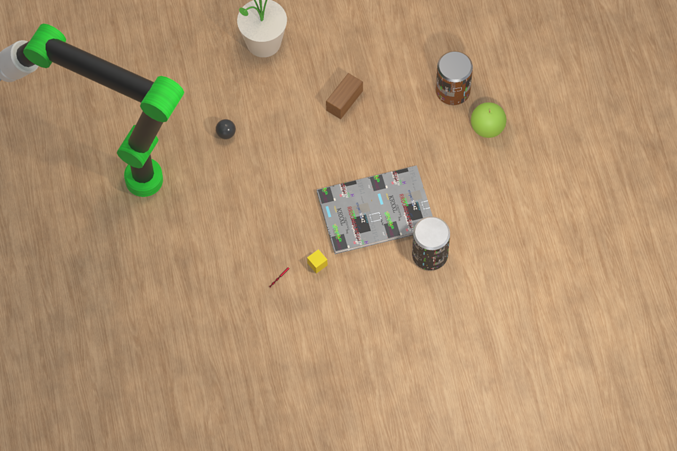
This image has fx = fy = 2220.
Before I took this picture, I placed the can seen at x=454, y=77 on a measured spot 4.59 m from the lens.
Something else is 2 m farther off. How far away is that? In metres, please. 6.59
